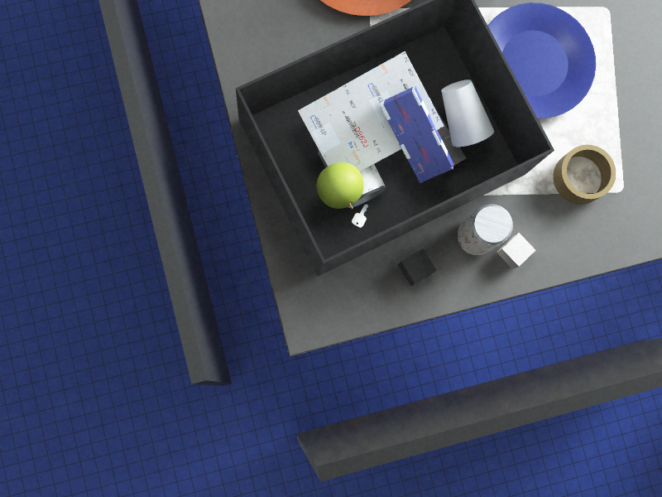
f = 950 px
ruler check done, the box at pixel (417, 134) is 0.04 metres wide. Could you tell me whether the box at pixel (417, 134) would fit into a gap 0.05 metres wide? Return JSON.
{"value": true}
